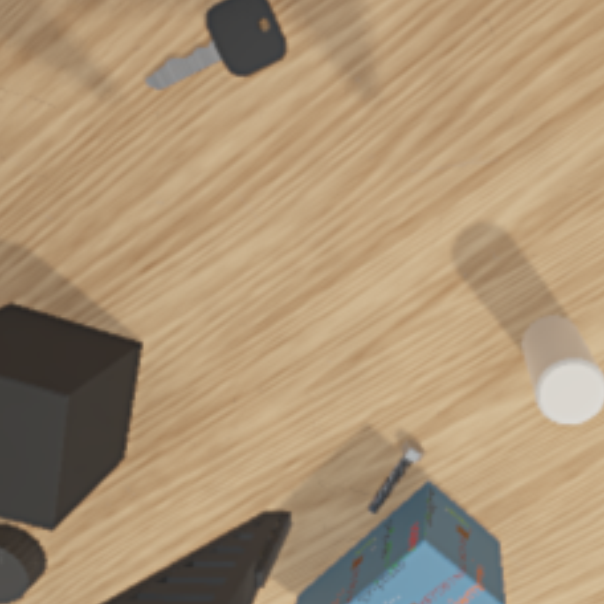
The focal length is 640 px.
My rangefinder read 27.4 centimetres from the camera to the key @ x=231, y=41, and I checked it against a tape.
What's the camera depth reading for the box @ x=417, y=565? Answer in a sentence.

The box @ x=417, y=565 sits 26.4 centimetres from the camera.

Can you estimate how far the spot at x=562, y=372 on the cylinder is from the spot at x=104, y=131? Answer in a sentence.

The distance from the spot at x=562, y=372 on the cylinder to the spot at x=104, y=131 is 20.9 centimetres.

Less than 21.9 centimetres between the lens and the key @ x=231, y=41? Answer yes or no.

no

